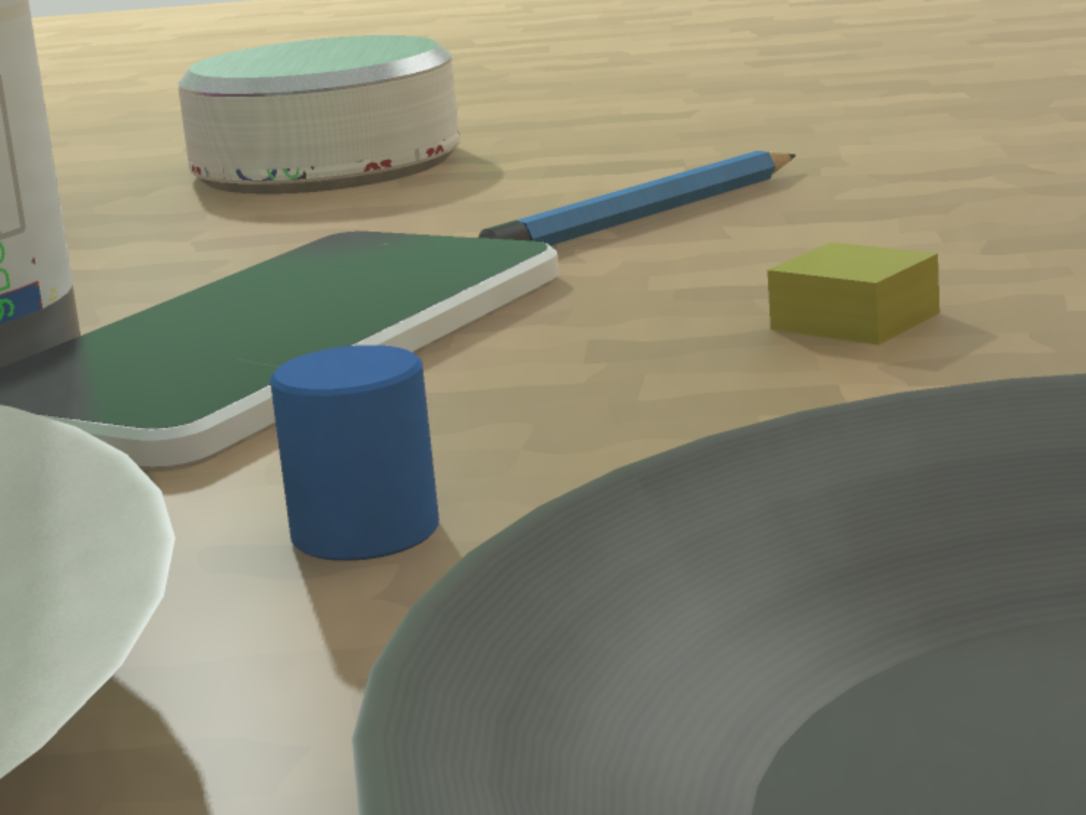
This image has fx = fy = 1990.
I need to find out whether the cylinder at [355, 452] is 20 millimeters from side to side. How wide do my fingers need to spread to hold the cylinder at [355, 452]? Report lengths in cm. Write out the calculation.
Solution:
Depth ≈ 31.4 cm
Endpoints: (280, 462), (430, 443)
Apparent size = sqrt((430 - 280)^2 + (462 - 443)^2) = 151 px
Physical size = depth * apparent size / focal length = 31.4 * 151 / 1990 = 2.4 cm
